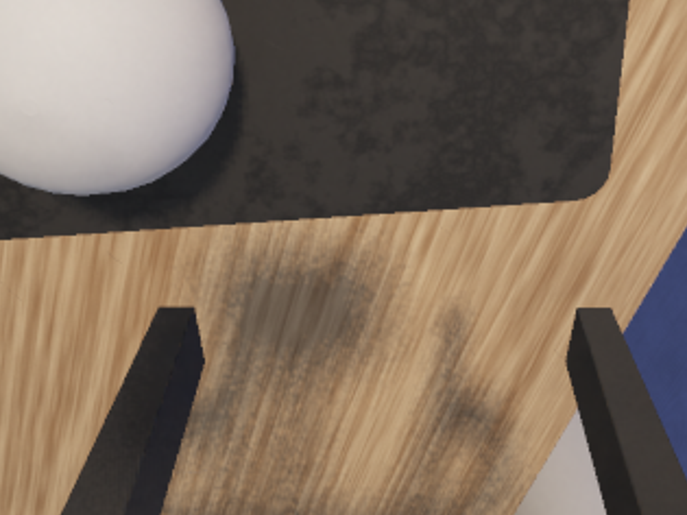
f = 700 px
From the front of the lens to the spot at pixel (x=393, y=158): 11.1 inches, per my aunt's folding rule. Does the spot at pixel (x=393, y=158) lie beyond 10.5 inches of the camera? yes
